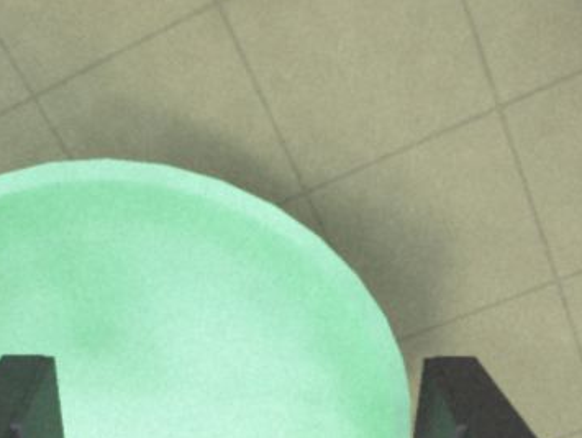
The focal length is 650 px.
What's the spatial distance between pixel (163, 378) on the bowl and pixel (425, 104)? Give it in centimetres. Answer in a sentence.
Between pixel (163, 378) on the bowl and pixel (425, 104), the distance is 7.4 centimetres.
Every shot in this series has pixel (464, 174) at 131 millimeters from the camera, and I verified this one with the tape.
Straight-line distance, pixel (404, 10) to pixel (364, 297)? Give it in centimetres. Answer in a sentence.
The 3D distance between pixel (404, 10) and pixel (364, 297) comes to 5.2 centimetres.
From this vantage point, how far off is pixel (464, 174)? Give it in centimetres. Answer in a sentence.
The distance from the camera to pixel (464, 174) is 13.1 centimetres.
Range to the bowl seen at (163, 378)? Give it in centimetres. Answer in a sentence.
The distance between the lens and the bowl seen at (163, 378) is 14 centimetres.
